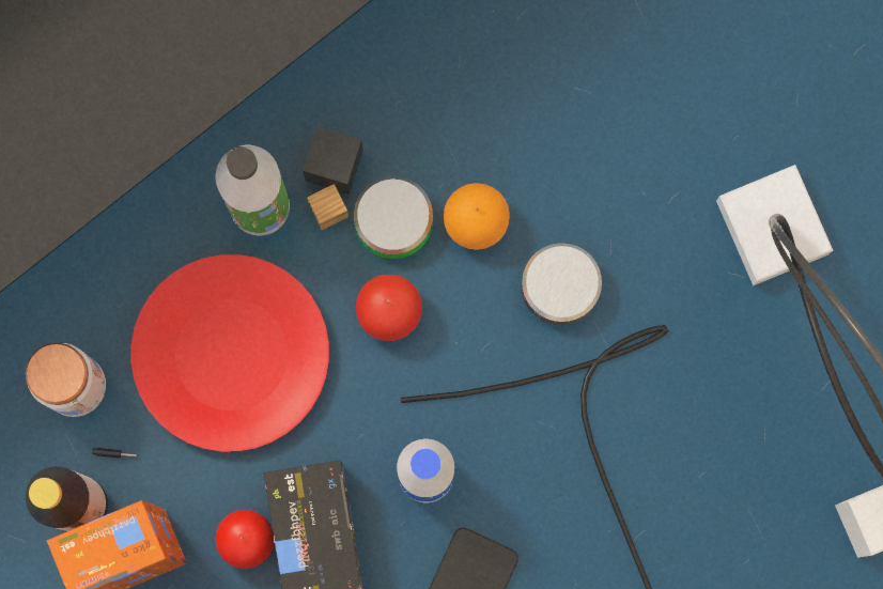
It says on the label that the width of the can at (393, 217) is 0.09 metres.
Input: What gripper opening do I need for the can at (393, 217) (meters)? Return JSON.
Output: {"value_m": 0.09}
